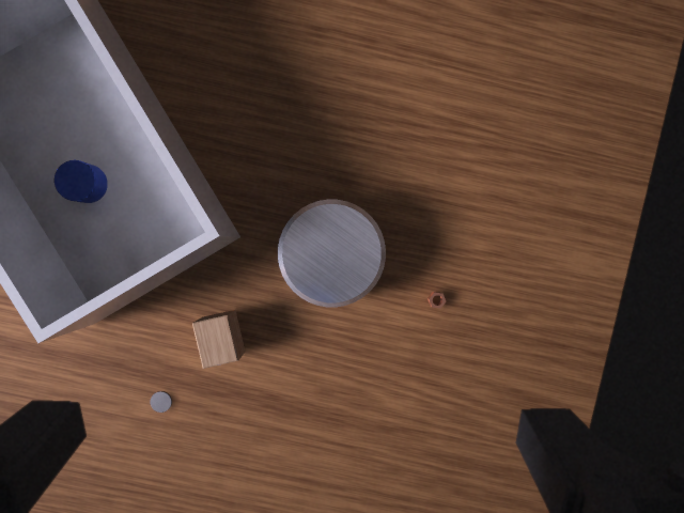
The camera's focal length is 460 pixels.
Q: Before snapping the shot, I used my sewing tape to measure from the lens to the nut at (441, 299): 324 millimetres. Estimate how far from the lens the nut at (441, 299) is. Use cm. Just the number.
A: 32.4
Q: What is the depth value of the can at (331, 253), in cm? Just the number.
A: 29.5
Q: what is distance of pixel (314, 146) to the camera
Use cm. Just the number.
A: 32.2
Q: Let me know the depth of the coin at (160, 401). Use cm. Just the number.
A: 32.3
